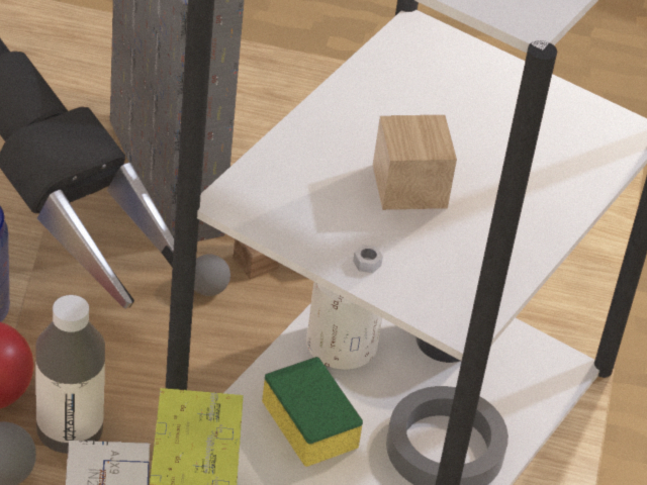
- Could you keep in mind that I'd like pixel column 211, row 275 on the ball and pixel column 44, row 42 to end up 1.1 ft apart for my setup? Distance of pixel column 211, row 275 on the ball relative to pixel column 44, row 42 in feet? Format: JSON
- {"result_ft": 1.4}
